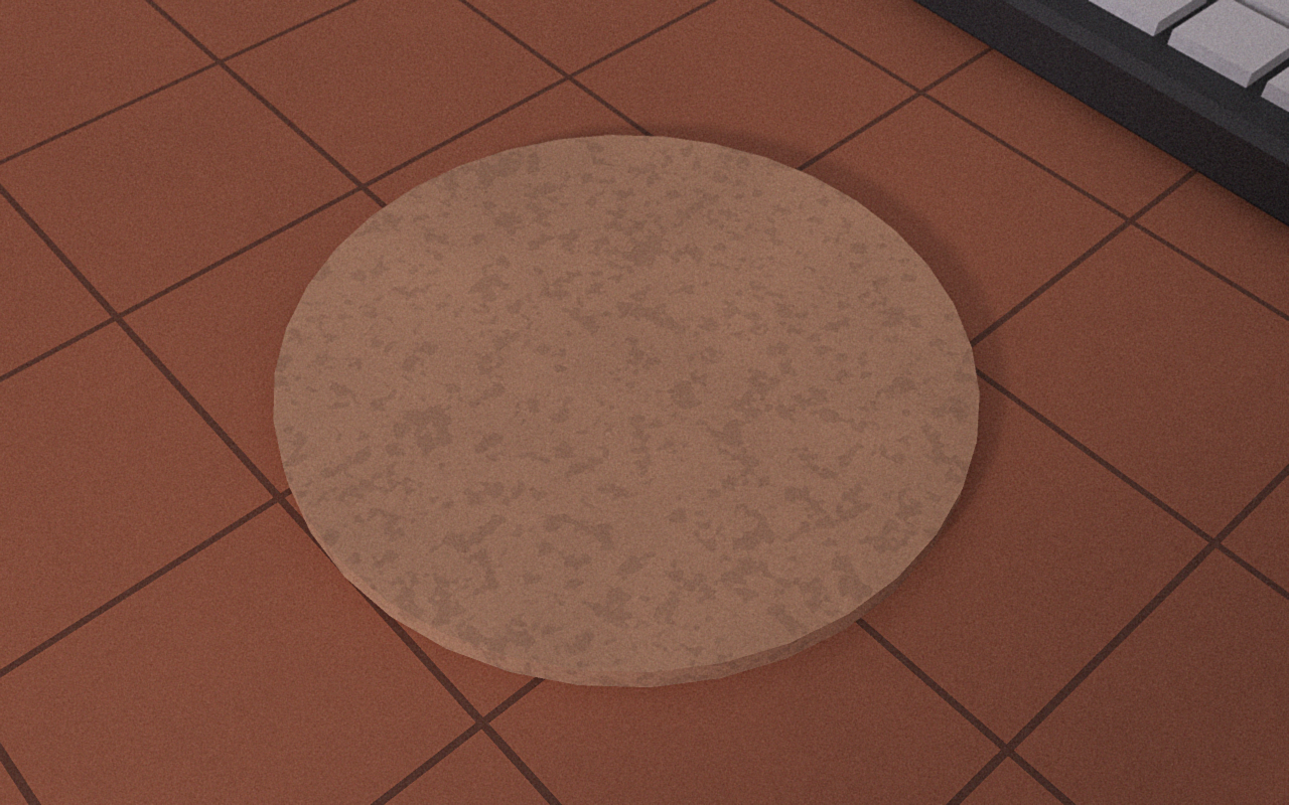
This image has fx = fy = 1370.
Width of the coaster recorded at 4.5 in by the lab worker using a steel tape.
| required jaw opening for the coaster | 4.5 in |
